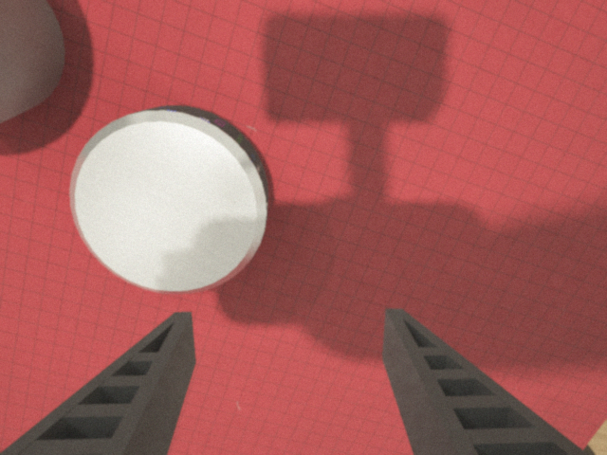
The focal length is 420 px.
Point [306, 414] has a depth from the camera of 27 cm.
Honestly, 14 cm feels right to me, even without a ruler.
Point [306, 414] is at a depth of 27 cm.
